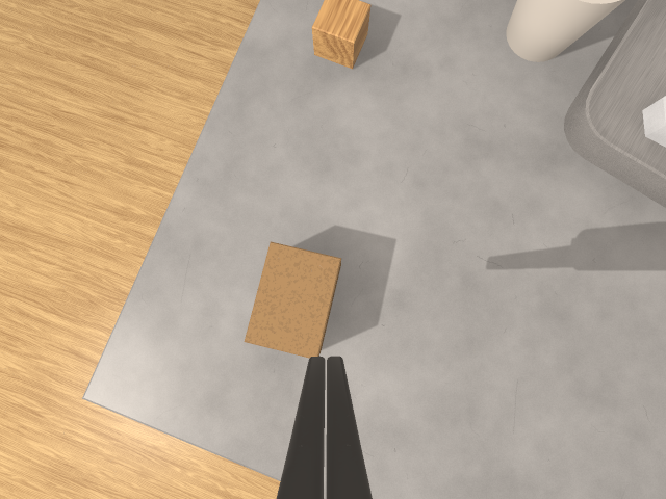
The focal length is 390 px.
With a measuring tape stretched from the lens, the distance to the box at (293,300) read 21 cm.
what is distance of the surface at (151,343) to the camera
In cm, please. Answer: 25.1 centimeters
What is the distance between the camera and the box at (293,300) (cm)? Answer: 21 centimeters
